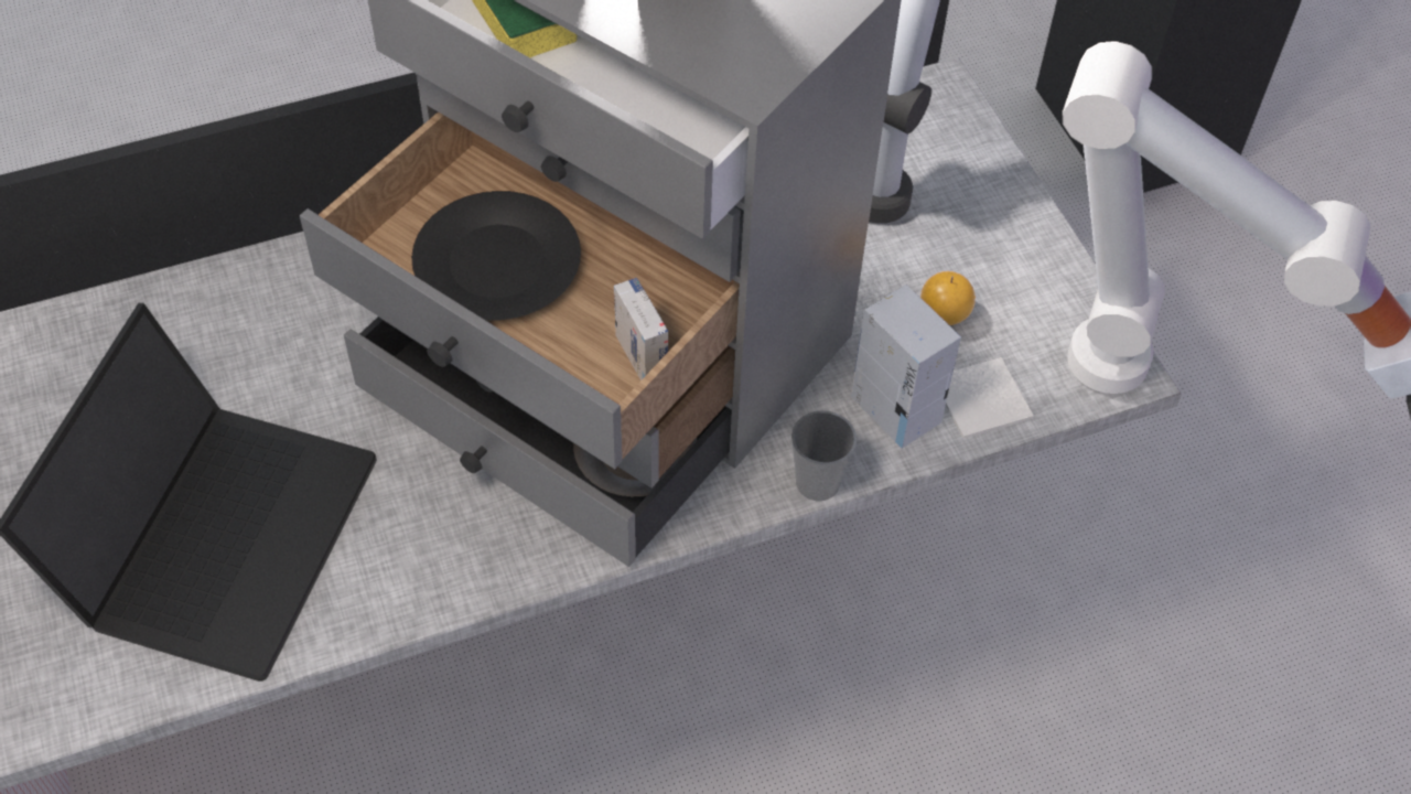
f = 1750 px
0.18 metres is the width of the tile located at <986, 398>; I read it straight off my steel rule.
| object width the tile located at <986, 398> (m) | 0.18 |
